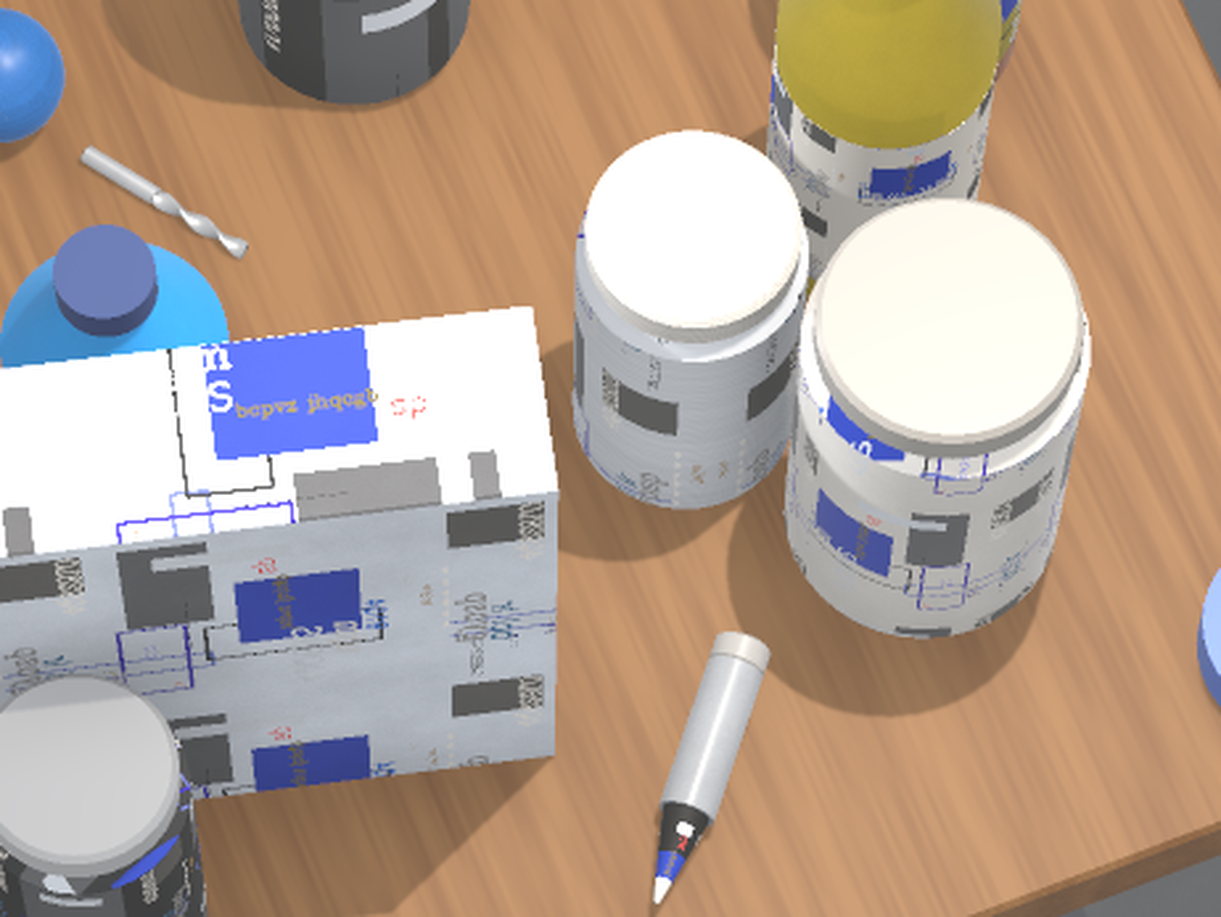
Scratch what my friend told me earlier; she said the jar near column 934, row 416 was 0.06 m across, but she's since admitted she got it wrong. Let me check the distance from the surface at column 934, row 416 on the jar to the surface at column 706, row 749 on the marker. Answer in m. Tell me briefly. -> Around 0.16 m.
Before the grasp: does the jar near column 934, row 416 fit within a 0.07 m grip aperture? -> Nope
